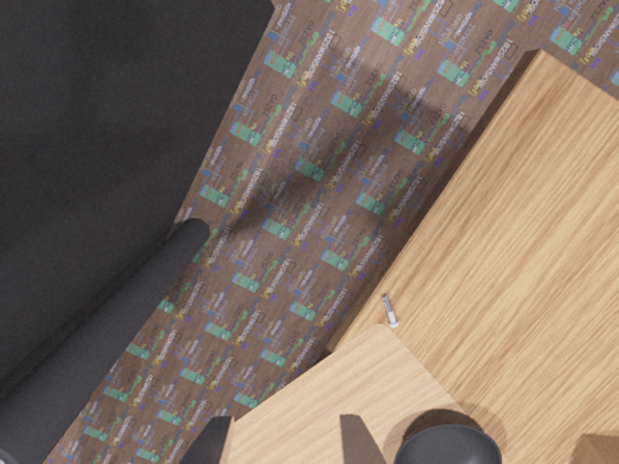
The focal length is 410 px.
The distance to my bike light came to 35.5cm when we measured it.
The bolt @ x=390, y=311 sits 40.1cm from the camera.
